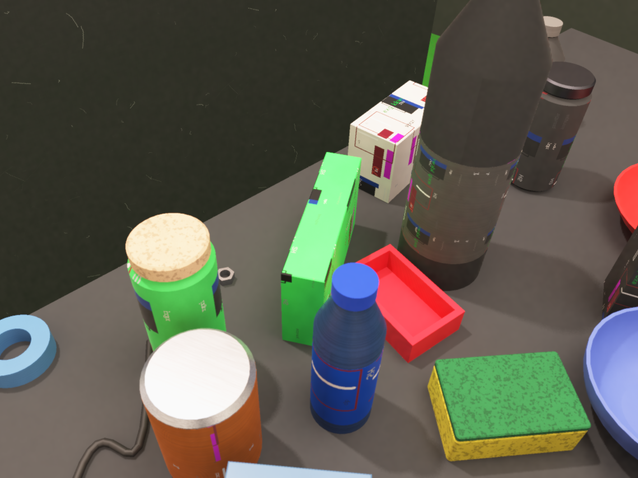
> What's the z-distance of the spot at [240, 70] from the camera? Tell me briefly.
Around 94.4 centimetres.
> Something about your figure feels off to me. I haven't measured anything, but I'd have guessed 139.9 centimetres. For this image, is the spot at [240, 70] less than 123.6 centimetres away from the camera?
Yes.
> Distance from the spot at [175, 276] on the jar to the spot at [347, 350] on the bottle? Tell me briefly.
approx 12.5 centimetres
